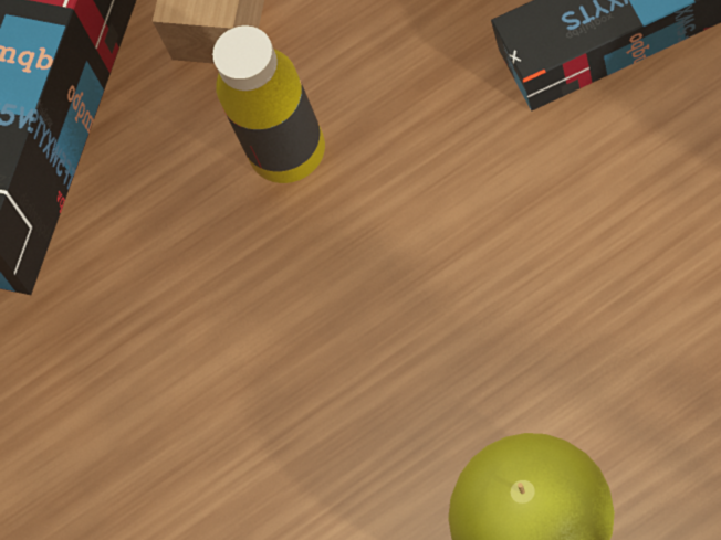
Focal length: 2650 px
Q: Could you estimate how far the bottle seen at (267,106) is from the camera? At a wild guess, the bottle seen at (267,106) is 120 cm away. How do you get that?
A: Actual size ≈ 4.1 cm
Edges: (230, 121), (302, 86)
Apparent size = √((302 − 230)² + (121 − 86)²) = 80 px
Depth = focal length × actual size ÷ apparent size = 2650 × 4.1 ÷ 80 = 135.8 cm
